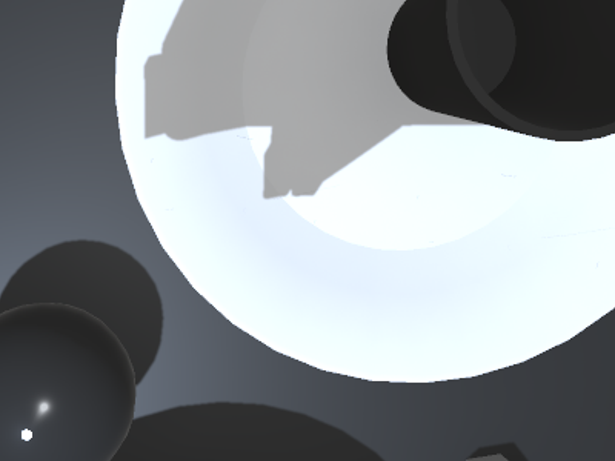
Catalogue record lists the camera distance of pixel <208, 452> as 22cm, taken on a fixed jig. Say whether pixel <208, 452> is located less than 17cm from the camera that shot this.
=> no
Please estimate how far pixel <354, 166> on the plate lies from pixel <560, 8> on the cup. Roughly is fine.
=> It comes to 7cm.
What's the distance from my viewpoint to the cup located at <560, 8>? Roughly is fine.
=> It's 20cm away.
